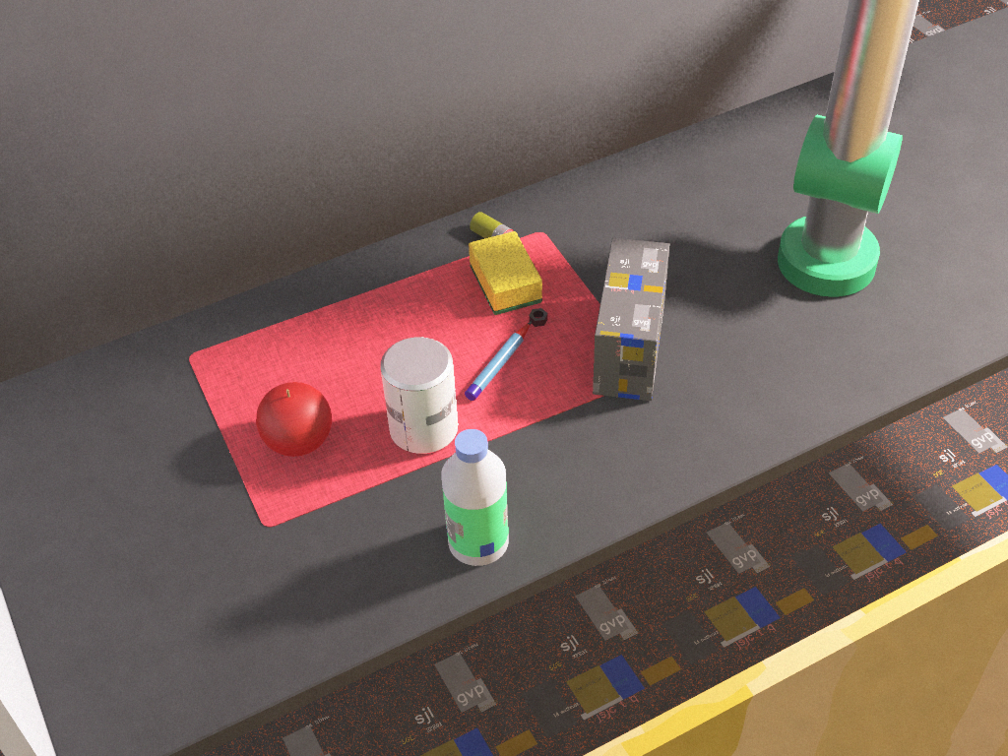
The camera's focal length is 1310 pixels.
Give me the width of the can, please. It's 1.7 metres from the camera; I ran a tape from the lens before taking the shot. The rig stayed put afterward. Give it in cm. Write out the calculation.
Depth ≈ 170.0 cm (given)
Edges: (385, 399), (454, 391)
Size in the image = √((454 − 385)² + (399 − 391)²) = 69 px
Real size = depth × size in the image / focal length = 170.0 × 69 / 1310 = 9.0 cm
